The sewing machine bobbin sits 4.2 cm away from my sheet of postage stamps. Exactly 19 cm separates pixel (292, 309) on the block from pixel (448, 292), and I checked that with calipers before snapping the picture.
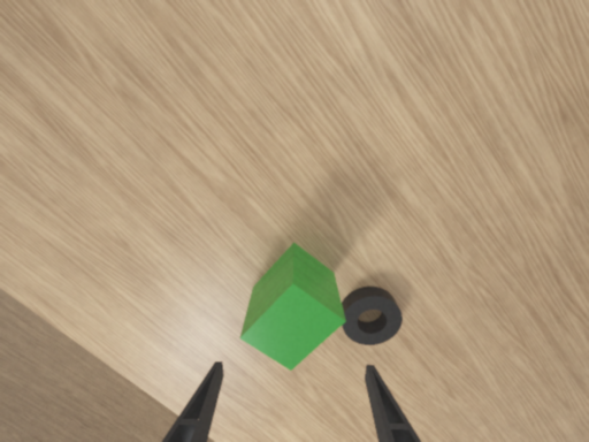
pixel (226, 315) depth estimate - 33 cm
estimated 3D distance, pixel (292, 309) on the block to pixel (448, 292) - 19 cm
